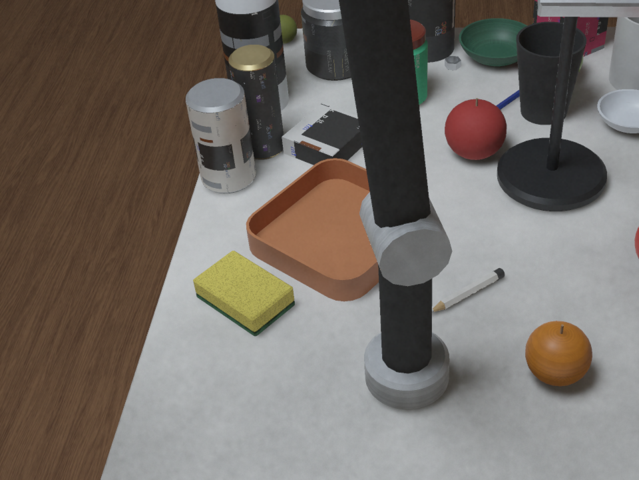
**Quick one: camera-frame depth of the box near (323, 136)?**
1163 millimeters

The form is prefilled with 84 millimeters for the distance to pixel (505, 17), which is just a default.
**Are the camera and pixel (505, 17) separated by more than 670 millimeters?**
yes

